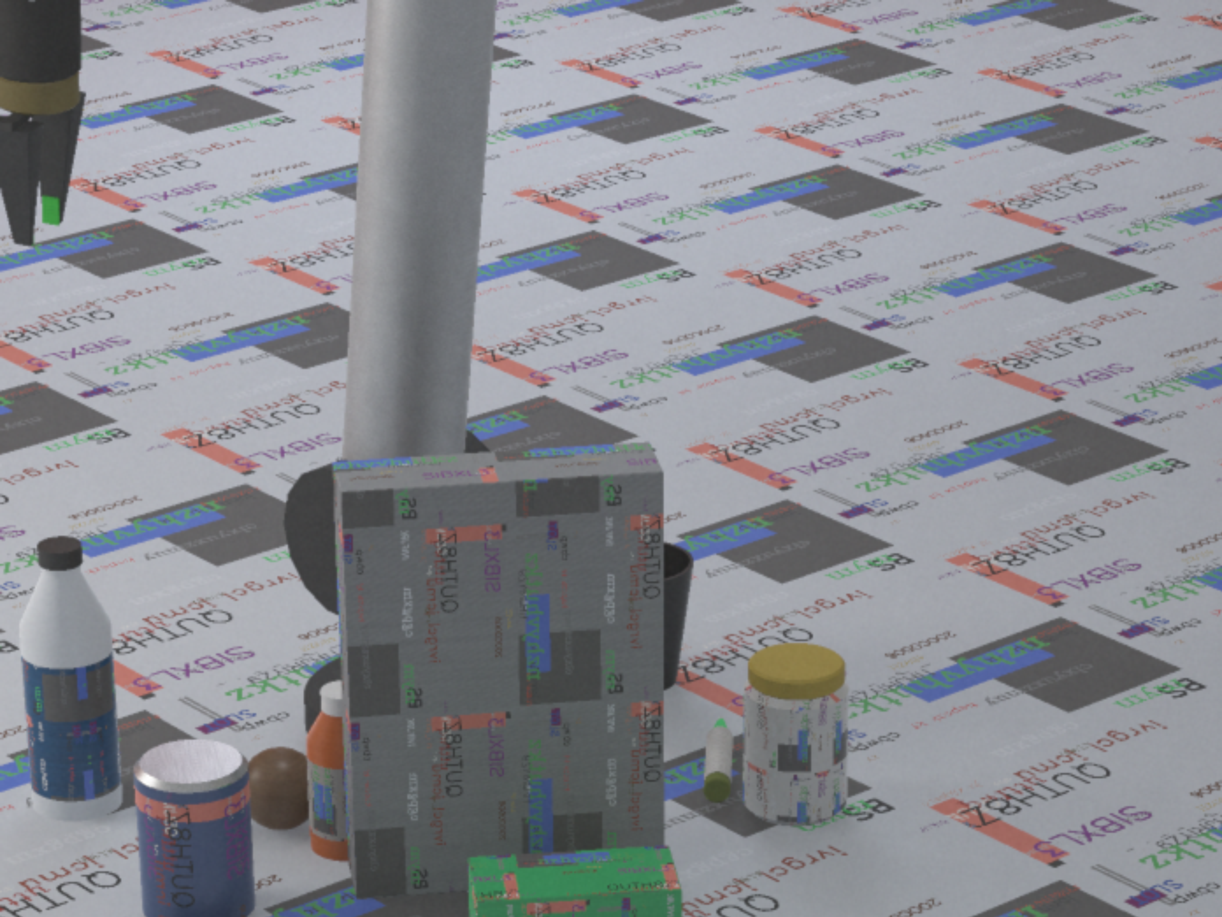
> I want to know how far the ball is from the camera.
It's 2.94 m away.
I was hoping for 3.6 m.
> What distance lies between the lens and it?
I'd say 2.94 m.
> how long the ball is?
Around 0.06 m, longest side.
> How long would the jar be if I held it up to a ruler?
0.12 m end to end.
